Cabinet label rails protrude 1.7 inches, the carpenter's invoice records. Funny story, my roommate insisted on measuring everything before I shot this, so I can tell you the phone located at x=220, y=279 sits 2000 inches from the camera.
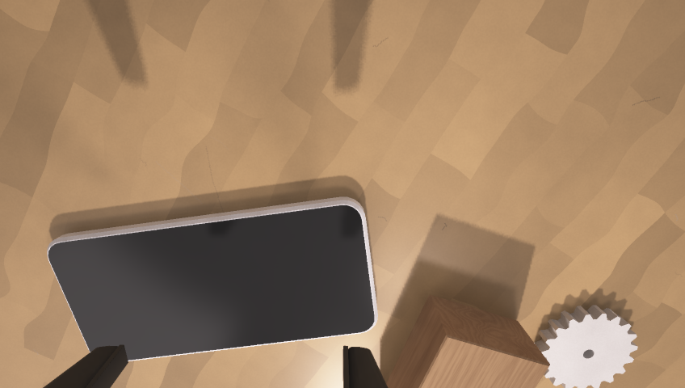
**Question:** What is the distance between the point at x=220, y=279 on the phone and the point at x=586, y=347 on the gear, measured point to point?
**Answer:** 7.8 inches

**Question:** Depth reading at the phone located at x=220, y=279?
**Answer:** It looks closer to 6.8 inches, so I'd double-check that 2000 inches.

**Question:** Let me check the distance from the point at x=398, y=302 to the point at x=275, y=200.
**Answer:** 3.4 inches

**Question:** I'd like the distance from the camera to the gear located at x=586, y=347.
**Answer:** 7.4 inches

